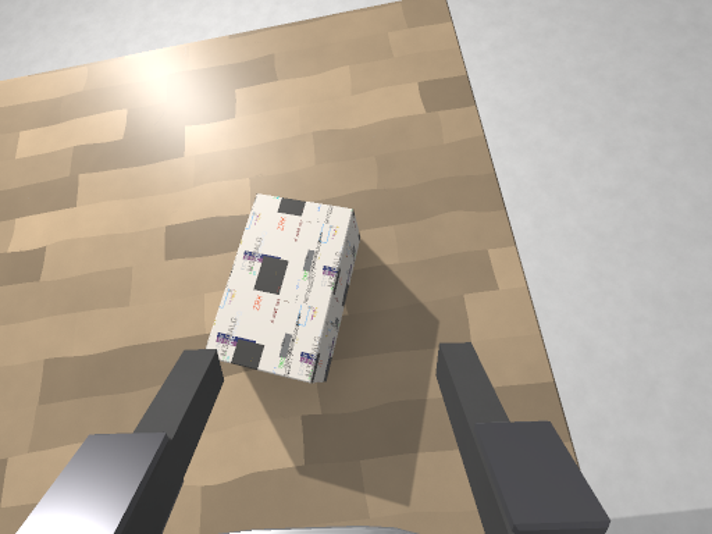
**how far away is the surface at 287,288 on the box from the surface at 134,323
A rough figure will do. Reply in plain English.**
Straight line: 6 inches.

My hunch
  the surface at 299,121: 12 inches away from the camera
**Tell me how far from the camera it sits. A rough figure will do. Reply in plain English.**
About 13 inches.

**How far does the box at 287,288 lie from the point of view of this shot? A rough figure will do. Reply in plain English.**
It's 9 inches away.

